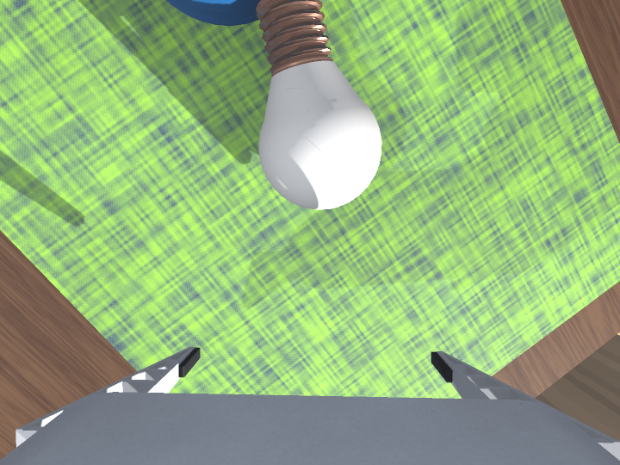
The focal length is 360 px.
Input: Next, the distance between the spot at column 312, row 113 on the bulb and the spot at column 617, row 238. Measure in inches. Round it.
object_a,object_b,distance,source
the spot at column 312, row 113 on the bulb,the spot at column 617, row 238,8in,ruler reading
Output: 8
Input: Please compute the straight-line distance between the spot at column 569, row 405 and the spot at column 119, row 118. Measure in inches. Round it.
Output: 24
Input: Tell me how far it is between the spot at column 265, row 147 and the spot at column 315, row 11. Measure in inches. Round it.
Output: 2
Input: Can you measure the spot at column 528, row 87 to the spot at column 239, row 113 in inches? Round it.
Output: 6
